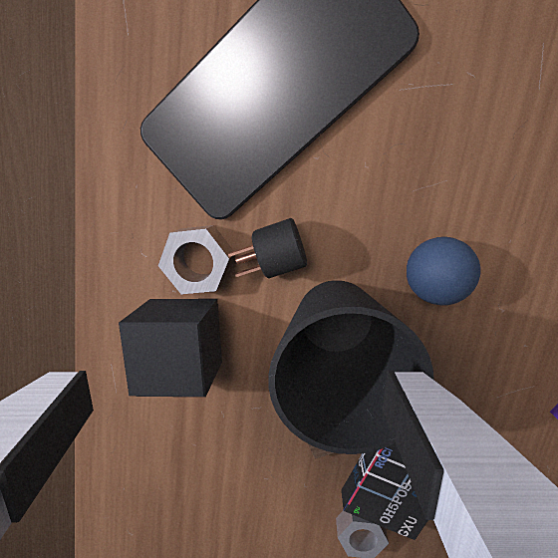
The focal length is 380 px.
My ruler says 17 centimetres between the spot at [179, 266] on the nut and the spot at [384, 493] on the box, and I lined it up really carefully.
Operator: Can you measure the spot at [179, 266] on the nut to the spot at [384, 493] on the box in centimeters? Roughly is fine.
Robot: 17 centimetres
